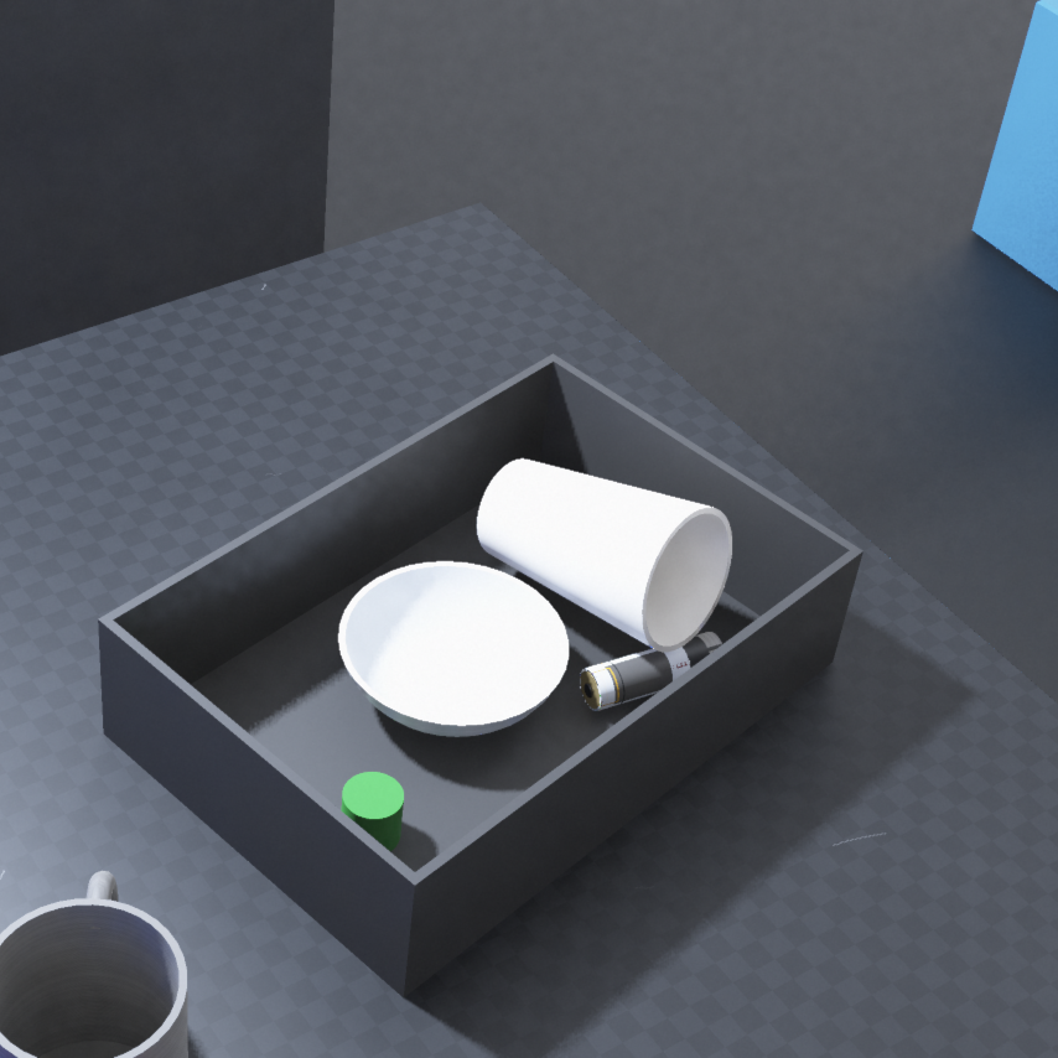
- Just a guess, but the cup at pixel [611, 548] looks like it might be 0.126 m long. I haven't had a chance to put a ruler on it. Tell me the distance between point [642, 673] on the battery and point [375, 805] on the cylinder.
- 0.158 m
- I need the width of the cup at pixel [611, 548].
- 0.062 m
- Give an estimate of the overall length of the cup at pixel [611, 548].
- 0.123 m
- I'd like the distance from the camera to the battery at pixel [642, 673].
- 1.03 m
